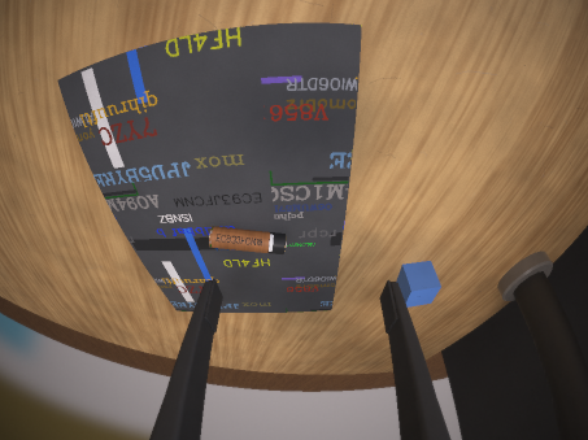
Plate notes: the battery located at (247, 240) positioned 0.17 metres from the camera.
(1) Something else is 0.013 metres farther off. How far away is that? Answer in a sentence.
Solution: It works out to 0.183 metres.
